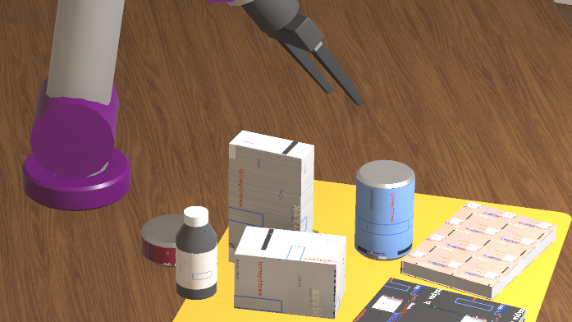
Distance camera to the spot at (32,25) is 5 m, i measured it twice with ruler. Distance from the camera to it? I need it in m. According to the information above, 5 m.
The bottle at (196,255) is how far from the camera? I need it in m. 4.07 m from the camera.
